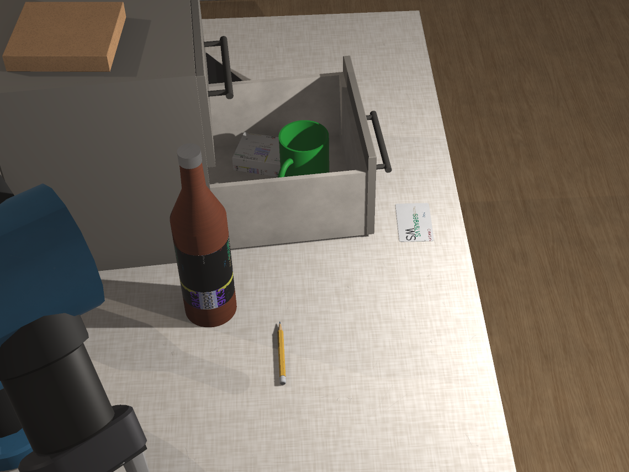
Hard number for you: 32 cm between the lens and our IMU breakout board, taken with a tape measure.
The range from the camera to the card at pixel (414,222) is 159 cm.
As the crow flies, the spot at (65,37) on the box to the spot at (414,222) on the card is 61 cm.
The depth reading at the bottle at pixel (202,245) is 133 cm.
